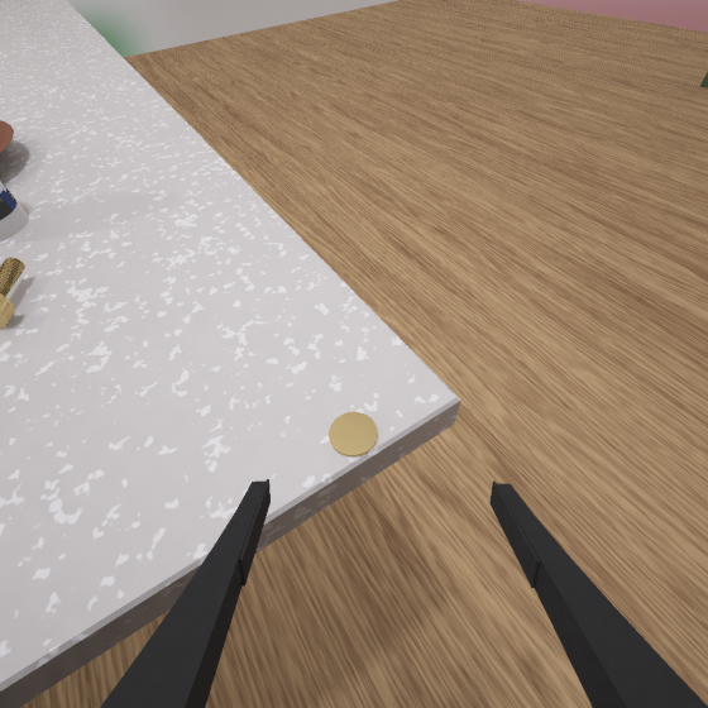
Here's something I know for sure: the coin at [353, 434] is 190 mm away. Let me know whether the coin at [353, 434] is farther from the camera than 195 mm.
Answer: No
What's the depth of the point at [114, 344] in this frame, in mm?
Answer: Around 240 mm
